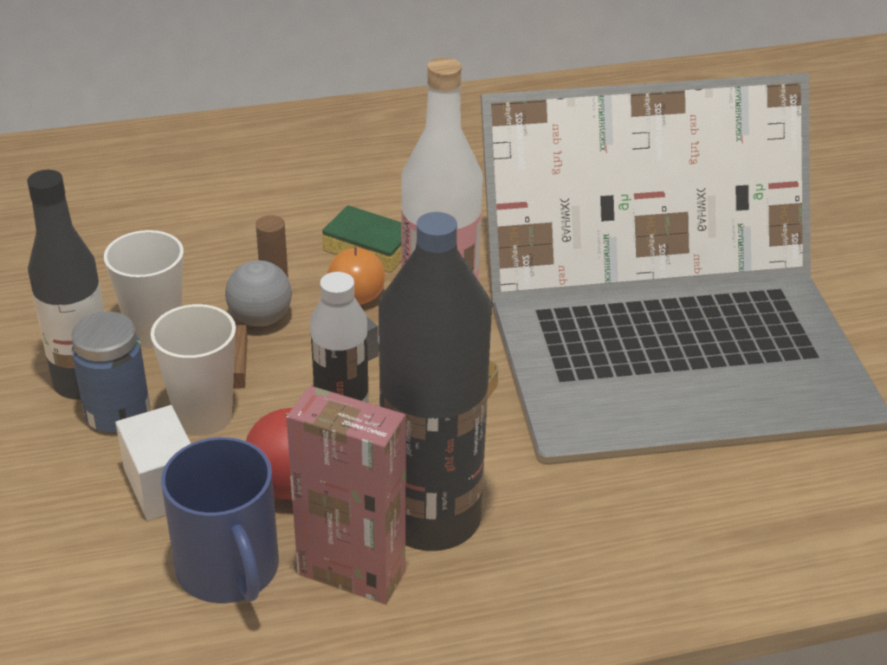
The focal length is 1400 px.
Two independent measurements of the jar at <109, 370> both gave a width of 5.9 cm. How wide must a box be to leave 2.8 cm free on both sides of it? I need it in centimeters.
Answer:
11.5 cm
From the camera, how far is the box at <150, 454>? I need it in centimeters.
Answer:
120 cm
